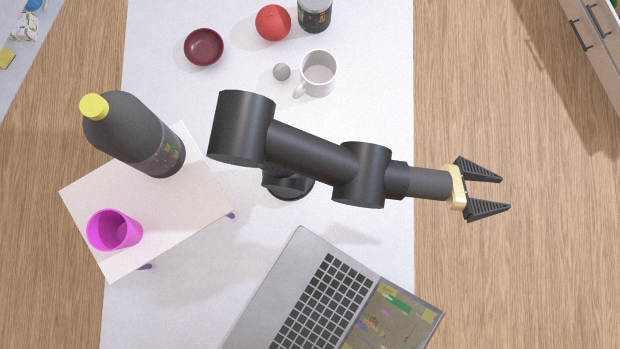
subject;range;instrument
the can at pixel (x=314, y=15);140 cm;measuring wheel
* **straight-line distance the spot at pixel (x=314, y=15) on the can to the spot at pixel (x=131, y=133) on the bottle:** 68 cm
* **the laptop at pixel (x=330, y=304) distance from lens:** 139 cm
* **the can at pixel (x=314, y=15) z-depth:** 140 cm
